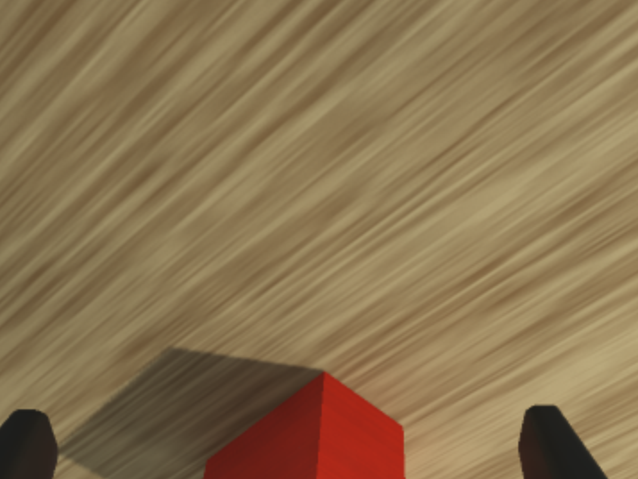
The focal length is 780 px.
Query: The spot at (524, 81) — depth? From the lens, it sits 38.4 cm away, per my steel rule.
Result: 38.4 cm
